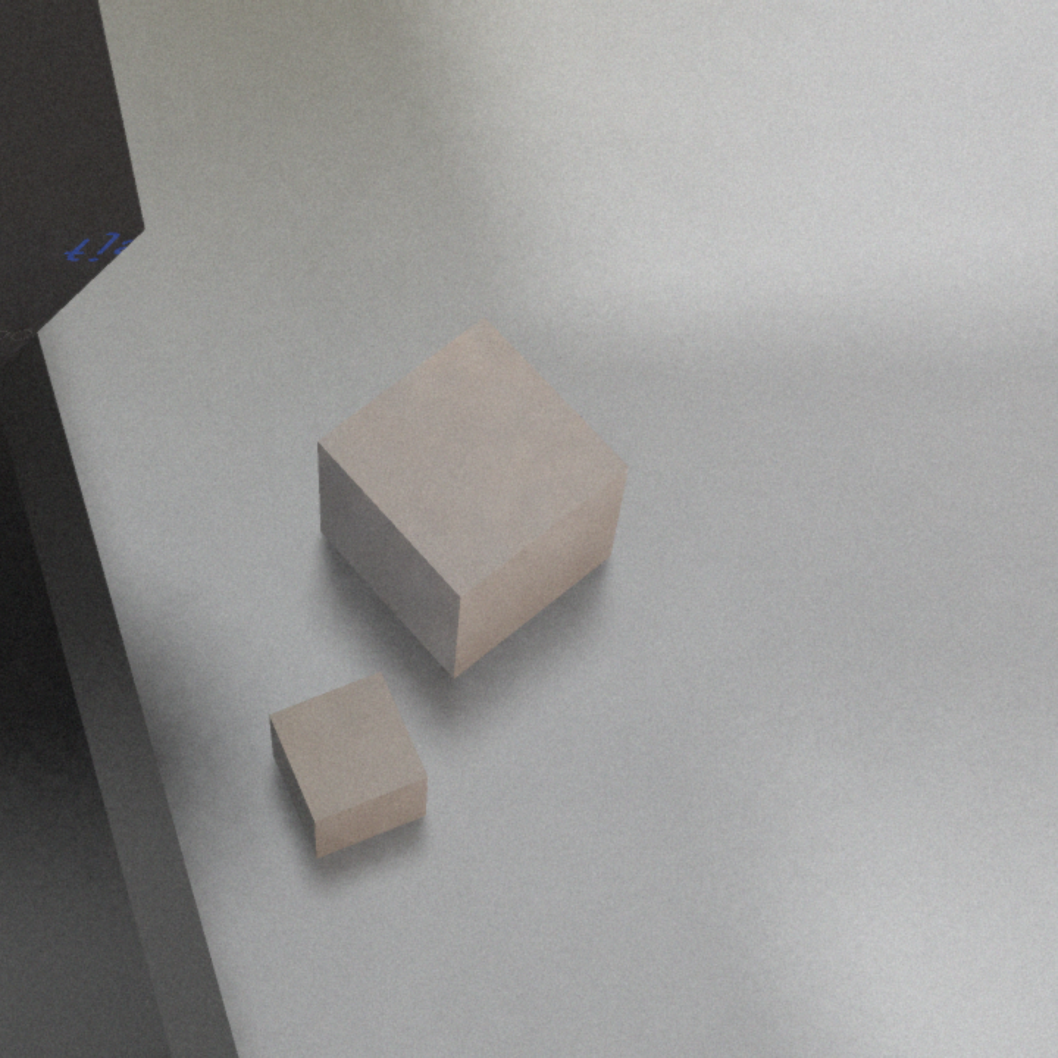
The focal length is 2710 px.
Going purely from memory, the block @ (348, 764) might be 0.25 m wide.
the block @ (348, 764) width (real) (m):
0.028
